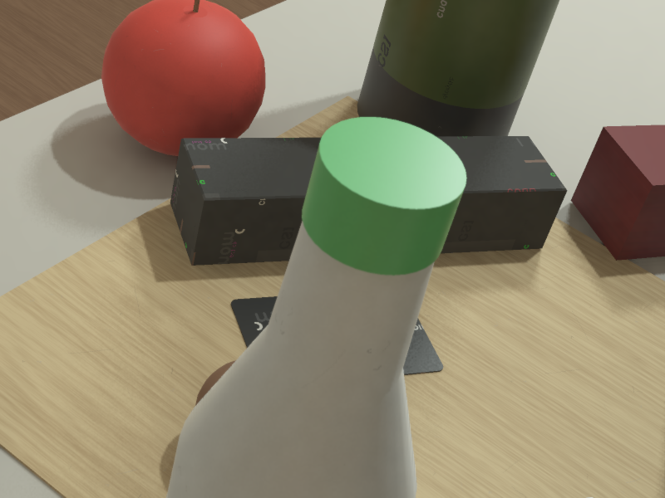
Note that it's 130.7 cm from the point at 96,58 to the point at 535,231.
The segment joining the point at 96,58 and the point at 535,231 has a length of 130.7 cm.
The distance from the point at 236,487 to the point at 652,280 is 39.9 cm.
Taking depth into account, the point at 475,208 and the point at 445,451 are 13.6 cm apart.
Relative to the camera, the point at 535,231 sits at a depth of 60.7 cm.
